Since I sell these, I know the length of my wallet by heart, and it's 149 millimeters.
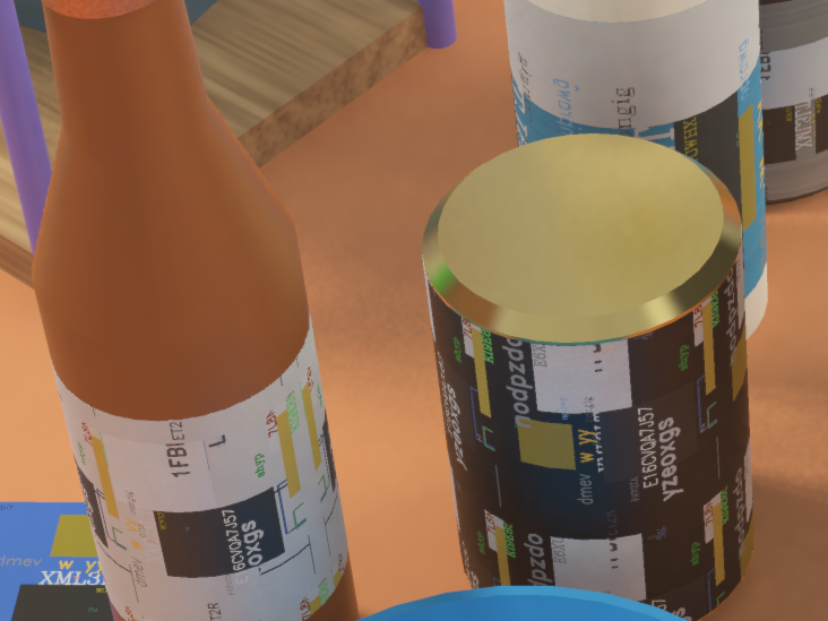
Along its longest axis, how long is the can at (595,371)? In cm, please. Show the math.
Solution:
Distance ≈ 76.7 cm
Opposite edges: (577, 135), (595, 590)
Span in the image = √((595 − 577)² + (590 − 135)²) = 455 px
Focal length ≈ 3190 px
Physical span = distance × span in the image ÷ focal length = 76.7 × 455 ÷ 3190 = 10.9 cm
